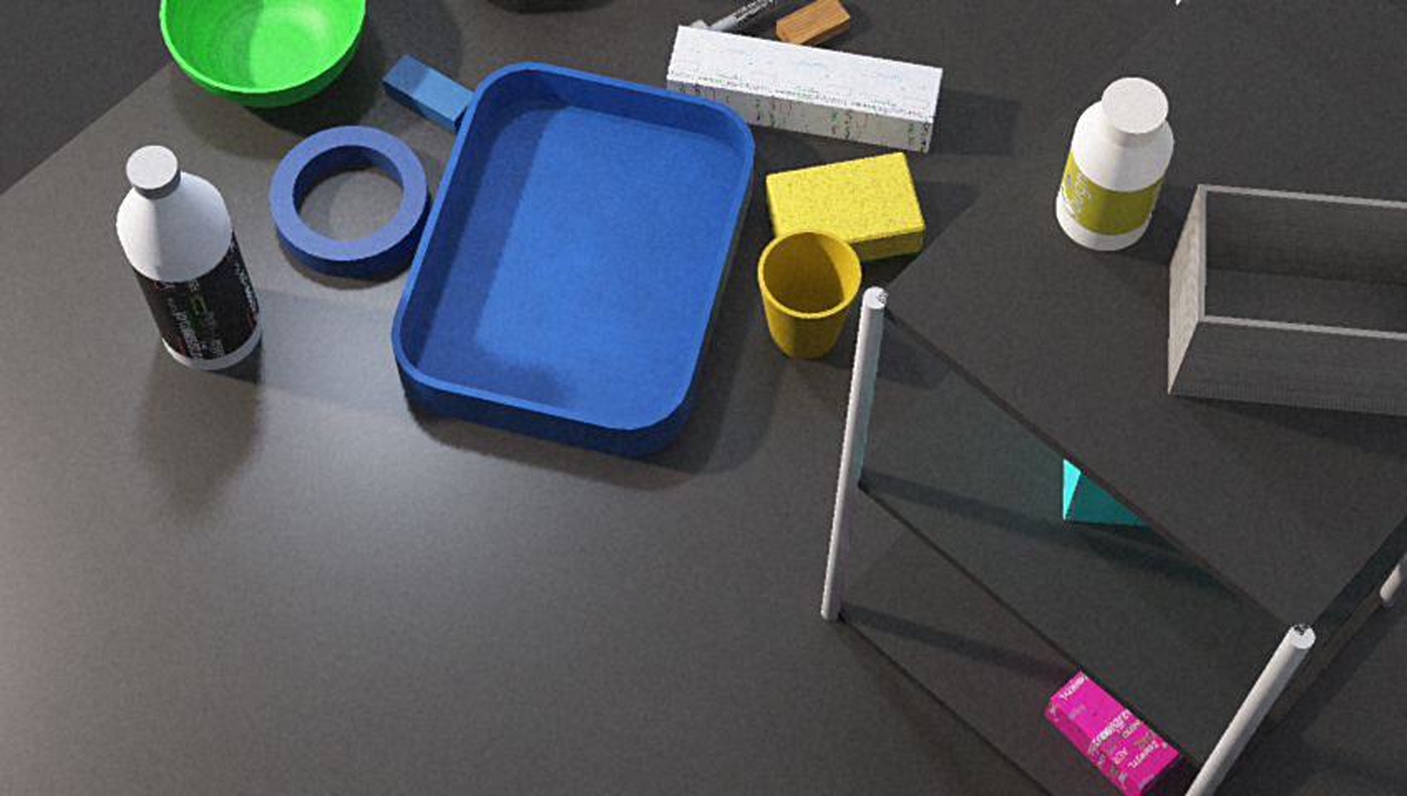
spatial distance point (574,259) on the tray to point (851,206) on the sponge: 0.2 metres
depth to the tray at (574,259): 1.6 metres
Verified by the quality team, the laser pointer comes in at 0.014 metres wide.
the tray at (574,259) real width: 0.2 metres
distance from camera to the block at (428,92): 1.7 metres
